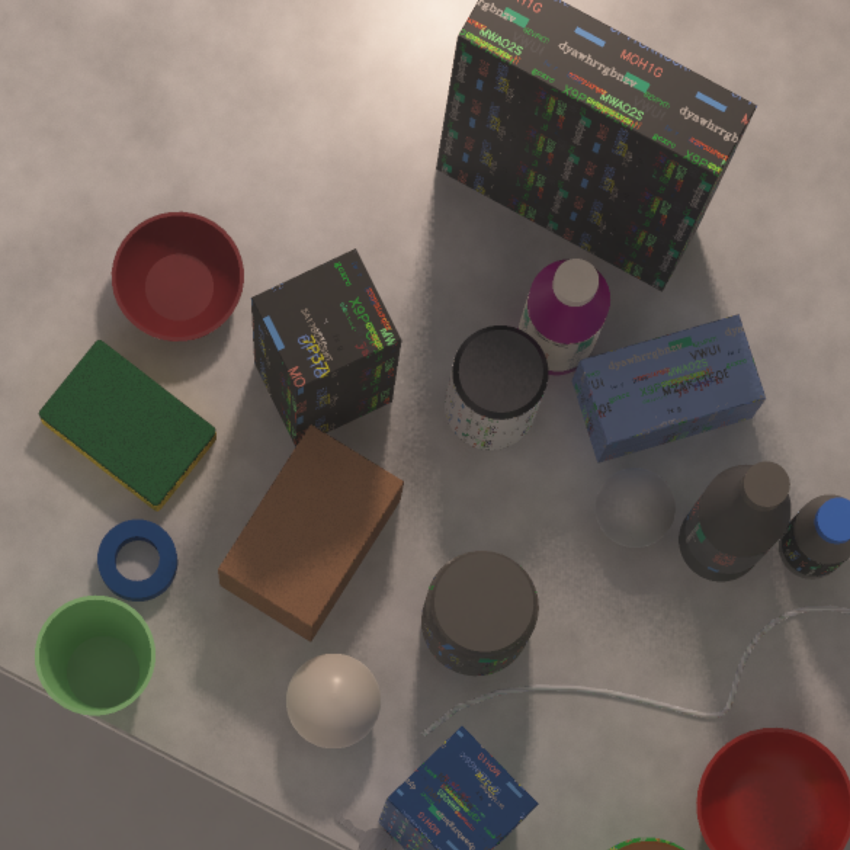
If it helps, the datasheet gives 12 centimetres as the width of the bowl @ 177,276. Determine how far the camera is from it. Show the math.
True size ≈ 12.0 cm, as given
Endpoints: (112, 276), (243, 276)
Size in the image = 243 - 112 = 131 px
Focal length ≈ 3260 px
Depth = focal length × true size / size in the image = 3260 × 12.0 / 131 = 298.6 cm
